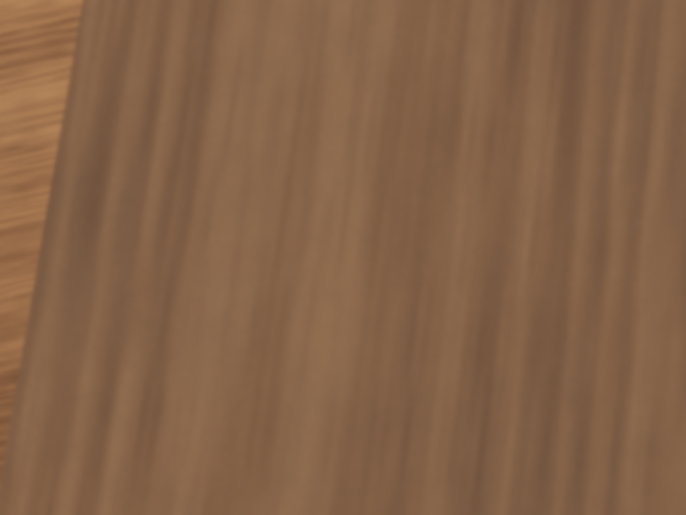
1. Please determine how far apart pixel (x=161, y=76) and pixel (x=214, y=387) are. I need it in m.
Around 0.04 meters
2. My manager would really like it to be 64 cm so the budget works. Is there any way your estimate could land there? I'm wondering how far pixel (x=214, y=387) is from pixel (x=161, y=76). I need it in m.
Around 0.04 meters
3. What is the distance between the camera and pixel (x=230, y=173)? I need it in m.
Around 0.497 meters
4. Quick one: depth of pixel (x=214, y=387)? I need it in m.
Around 0.485 meters
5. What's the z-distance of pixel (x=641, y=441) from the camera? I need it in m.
Around 0.48 meters
